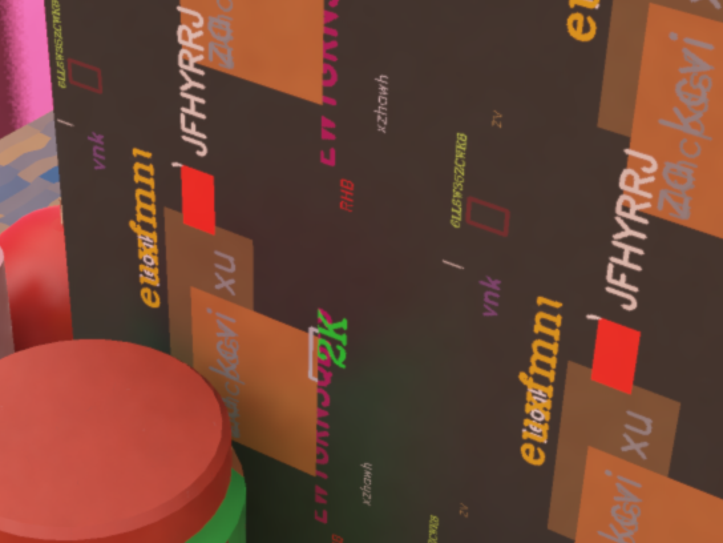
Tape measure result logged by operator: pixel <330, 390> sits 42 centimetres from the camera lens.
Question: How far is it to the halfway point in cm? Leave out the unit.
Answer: 21

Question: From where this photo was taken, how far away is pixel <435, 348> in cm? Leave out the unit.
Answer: 39

